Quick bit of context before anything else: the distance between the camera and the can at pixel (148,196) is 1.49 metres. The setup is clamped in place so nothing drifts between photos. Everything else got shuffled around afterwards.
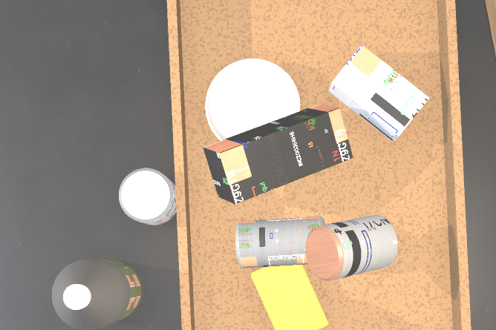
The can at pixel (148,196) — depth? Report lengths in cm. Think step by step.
Distance = 149.0 cm (given)
So the depth is 149.0 cm.
